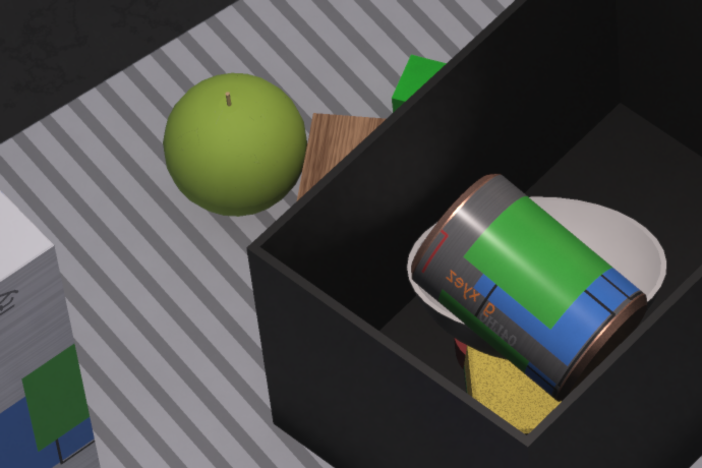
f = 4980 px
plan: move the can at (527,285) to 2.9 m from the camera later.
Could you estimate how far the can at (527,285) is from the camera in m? around 2.62 m
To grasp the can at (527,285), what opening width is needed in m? around 0.07 m
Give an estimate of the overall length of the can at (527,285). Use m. around 0.11 m
